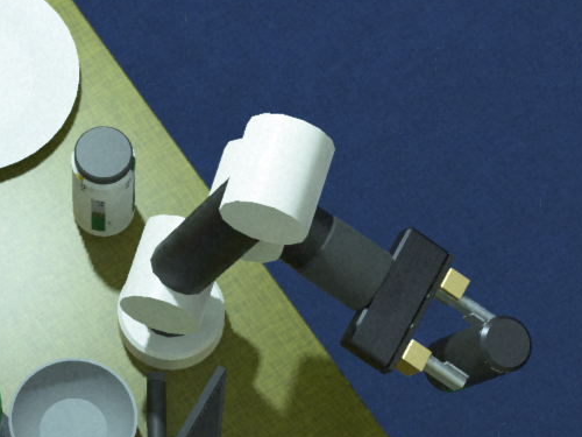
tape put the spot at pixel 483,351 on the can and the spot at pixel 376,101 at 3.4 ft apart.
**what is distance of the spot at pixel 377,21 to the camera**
13.9 ft

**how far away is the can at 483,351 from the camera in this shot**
10.5 ft

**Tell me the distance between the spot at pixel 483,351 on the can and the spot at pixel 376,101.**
3.4 ft

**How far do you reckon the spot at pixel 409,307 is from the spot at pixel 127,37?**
3.5 ft

